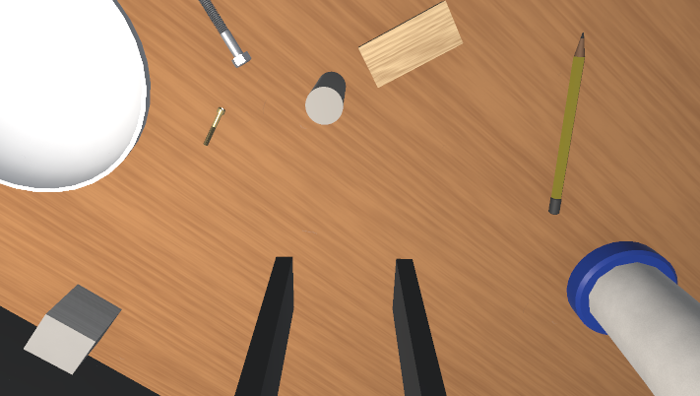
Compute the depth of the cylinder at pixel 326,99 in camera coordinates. Approximately 26.1 cm
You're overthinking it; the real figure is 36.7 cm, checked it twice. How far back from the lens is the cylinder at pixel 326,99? 36.7 cm
